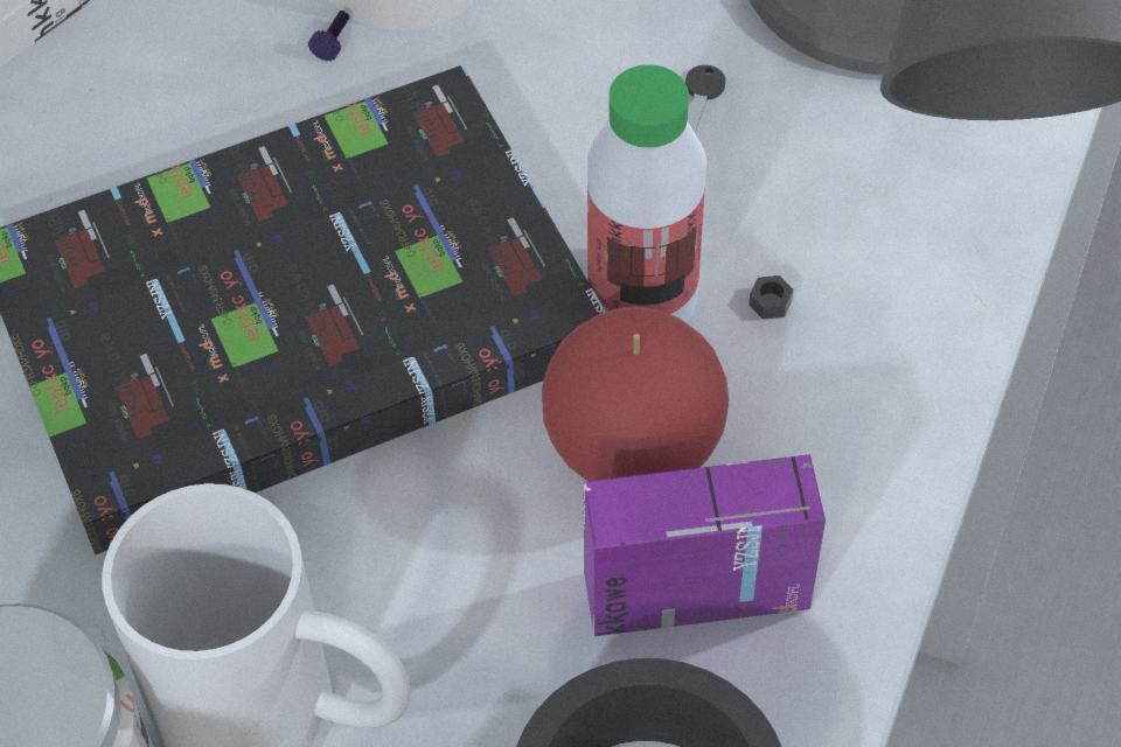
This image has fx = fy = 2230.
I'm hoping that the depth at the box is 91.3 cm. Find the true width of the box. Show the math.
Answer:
Depth ≈ 81.3 cm
Opposite edges: (584, 559), (823, 530)
Size in the image = √((823 − 584)² + (559 − 530)²) = 241 px
Real size = depth × size in the image / focal length = 81.3 × 241 / 2230 = 8.8 cm
